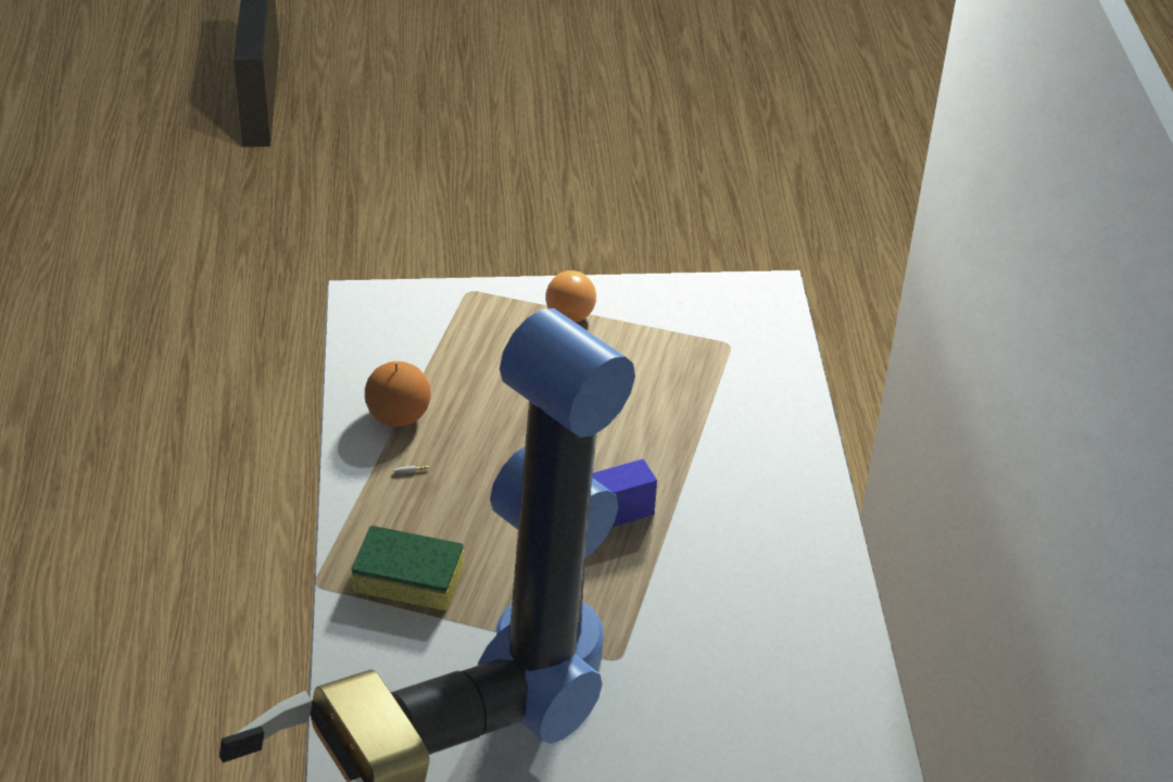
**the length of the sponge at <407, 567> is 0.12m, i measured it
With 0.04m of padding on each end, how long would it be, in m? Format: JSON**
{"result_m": 0.2}

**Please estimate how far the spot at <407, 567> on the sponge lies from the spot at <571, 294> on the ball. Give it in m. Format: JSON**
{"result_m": 0.5}

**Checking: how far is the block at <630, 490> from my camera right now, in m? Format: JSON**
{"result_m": 2.25}

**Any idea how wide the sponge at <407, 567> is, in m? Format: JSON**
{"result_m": 0.08}

